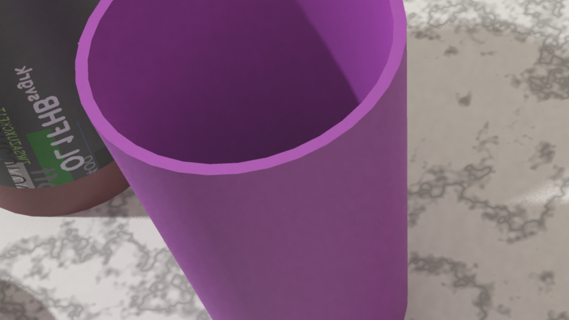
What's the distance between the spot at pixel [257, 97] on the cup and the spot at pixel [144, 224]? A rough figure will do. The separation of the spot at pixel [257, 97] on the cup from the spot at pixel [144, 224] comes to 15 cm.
15 cm
